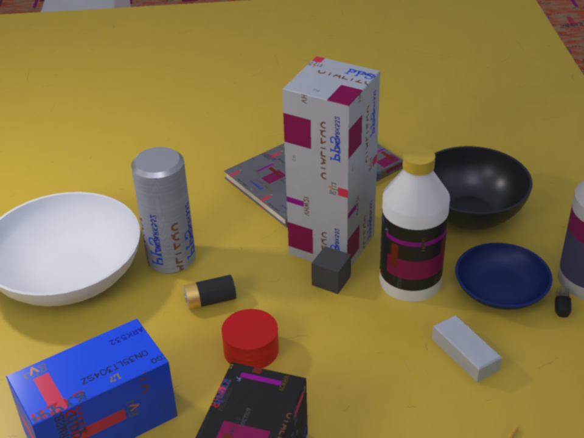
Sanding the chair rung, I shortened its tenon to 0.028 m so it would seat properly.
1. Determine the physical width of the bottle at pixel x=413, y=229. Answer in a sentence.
In reality, the bottle at pixel x=413, y=229 is 0.063 m wide.
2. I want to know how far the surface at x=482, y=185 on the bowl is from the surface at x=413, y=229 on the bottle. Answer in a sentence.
The direct distance between the surface at x=482, y=185 on the bowl and the surface at x=413, y=229 on the bottle works out to 0.225 m.
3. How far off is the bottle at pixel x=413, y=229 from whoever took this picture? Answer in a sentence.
Relative to the camera, the bottle at pixel x=413, y=229 sits at a depth of 0.882 m.
